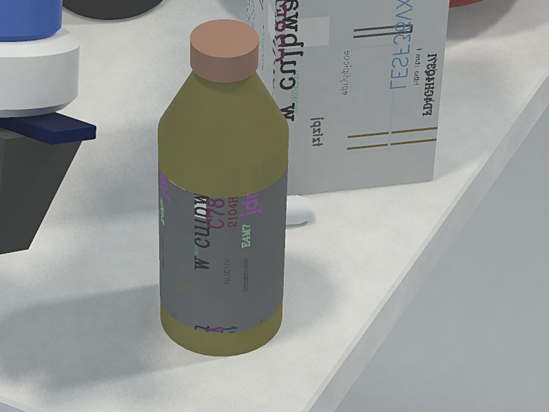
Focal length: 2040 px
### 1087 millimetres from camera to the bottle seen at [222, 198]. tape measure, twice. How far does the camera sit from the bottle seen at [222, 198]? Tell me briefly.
In camera coordinates, the bottle seen at [222, 198] has a depth of 1087 millimetres.

